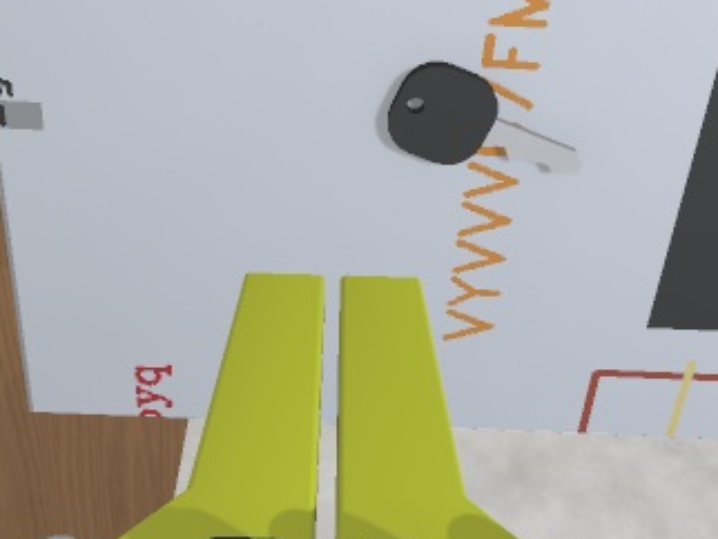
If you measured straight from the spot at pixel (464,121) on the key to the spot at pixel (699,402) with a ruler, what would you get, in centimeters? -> About 11.4 cm apart.
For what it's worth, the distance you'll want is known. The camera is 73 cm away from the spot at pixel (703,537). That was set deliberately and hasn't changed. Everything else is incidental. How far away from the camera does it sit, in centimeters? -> 73 cm, going by the figure you gave.
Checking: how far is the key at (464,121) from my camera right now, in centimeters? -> 22.3 cm from the camera.
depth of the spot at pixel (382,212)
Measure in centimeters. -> 24.1 cm from the camera.
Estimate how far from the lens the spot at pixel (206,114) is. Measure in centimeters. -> 22.4 cm.
